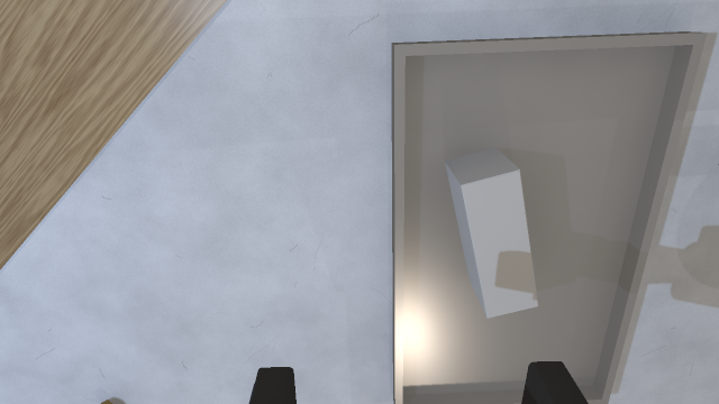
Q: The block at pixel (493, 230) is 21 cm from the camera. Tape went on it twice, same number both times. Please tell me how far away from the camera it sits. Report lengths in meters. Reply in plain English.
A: The depth is 0.21 m.
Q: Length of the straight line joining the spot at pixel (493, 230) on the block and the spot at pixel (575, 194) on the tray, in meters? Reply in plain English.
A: 0.069 m
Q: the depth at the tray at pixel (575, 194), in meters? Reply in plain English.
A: Depth: 0.244 m.
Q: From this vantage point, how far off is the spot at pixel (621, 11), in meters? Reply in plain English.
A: The camera is 0.209 m from the spot at pixel (621, 11).
